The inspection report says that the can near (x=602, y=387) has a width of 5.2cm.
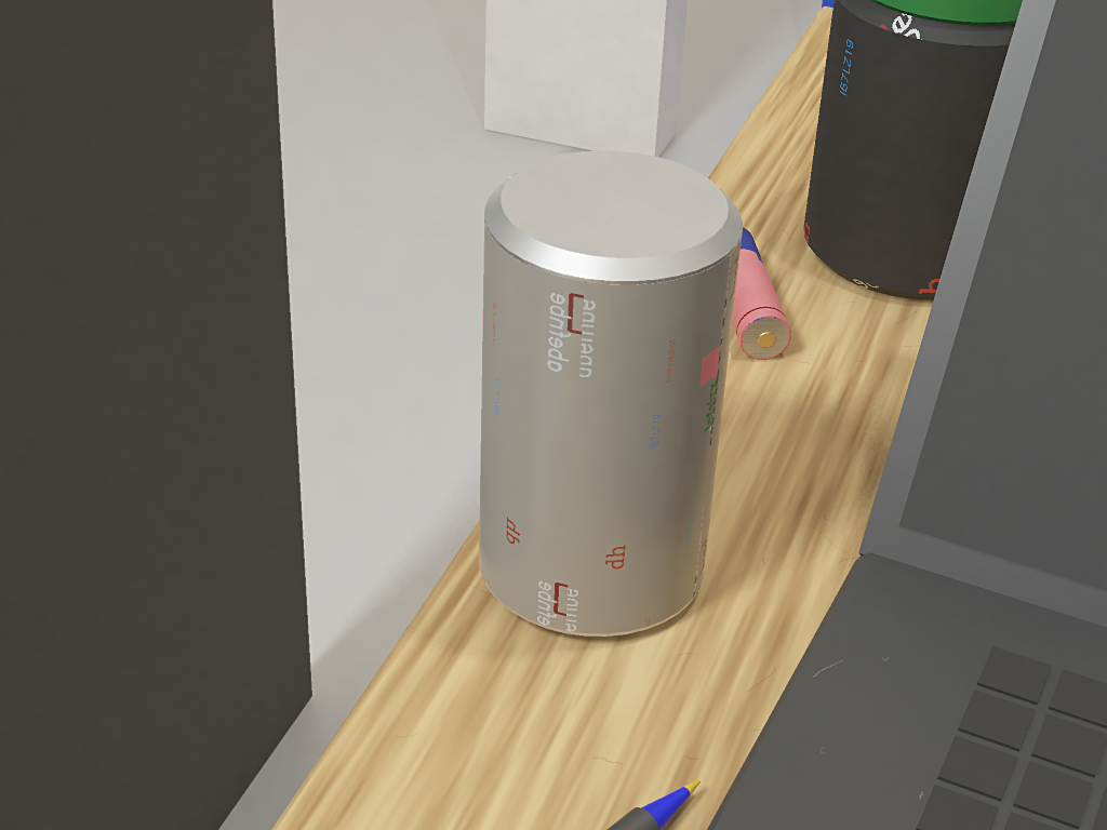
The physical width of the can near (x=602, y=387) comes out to 5.2cm.
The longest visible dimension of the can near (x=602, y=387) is 10.8cm.
